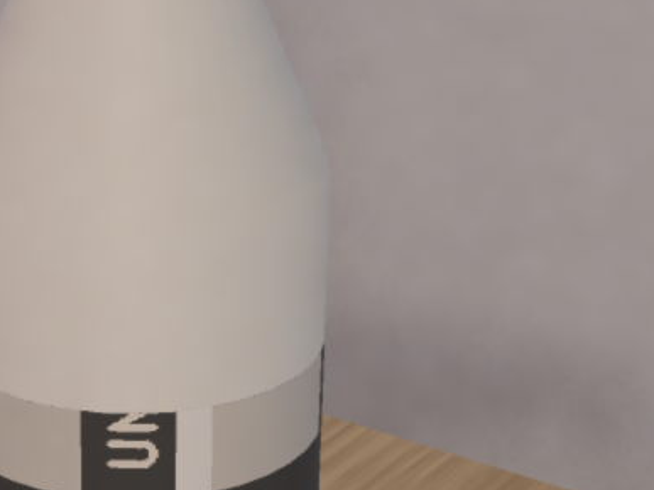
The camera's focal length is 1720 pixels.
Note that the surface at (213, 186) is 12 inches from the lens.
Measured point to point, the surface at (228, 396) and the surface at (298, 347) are 0.7 inches apart.
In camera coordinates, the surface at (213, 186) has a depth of 12 inches.
